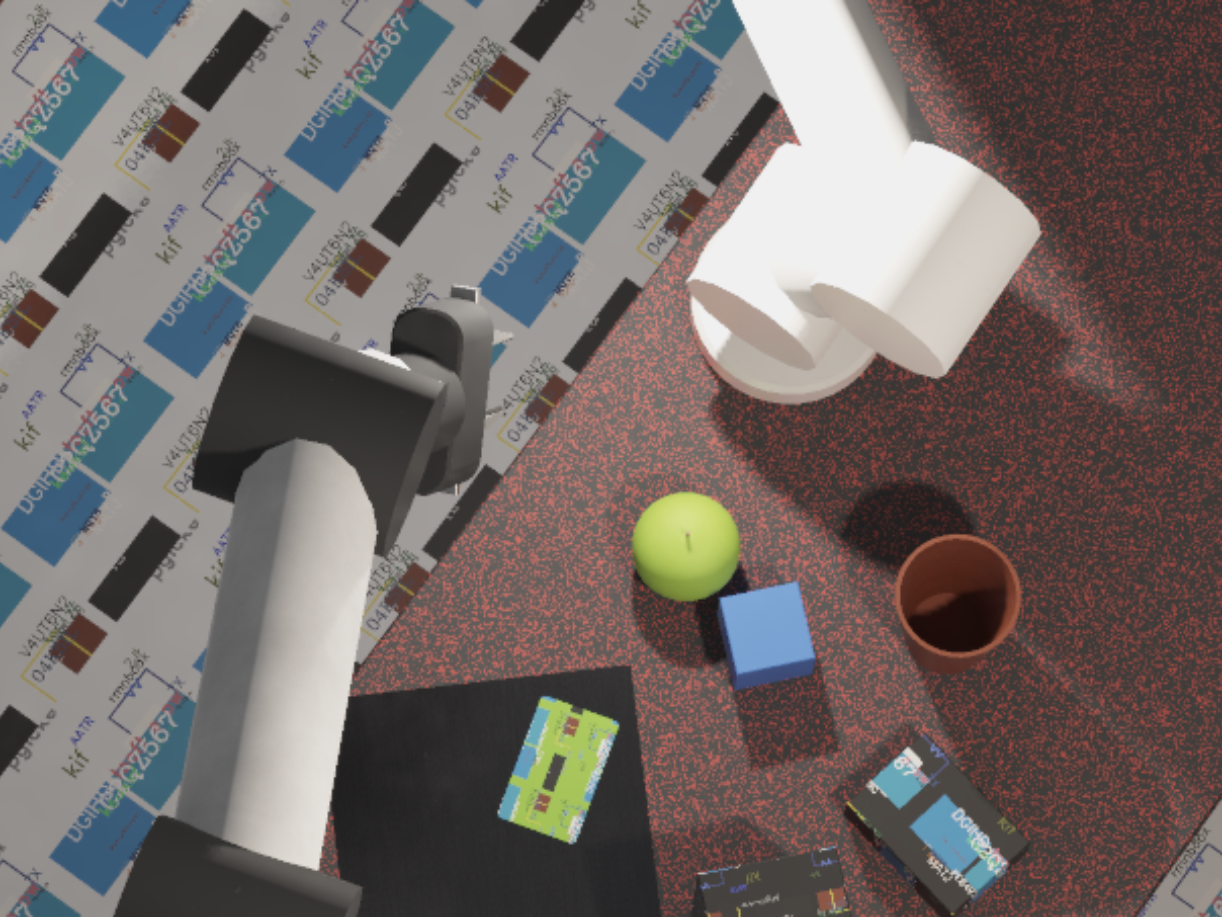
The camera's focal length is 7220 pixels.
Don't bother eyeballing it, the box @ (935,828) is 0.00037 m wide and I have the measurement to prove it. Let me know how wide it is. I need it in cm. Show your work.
0.00037 m can't be right, so I'll go by the picture.
Distance ≈ 464.6 cm
Endpoints: (883, 772), (990, 885)
Apparent span = √((990 − 883)² + (885 − 772)²) = 156 px
Actual span = distance × apparent span / focal length = 464.6 × 156 / 7220 = 10.0 cm
